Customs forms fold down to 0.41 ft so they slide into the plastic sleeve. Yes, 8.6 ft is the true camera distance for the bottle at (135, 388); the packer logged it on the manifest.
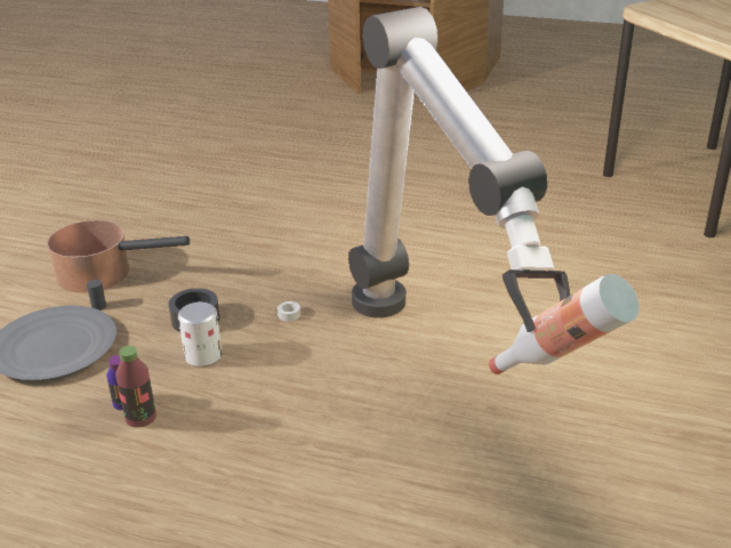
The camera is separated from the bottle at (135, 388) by 8.6 ft.
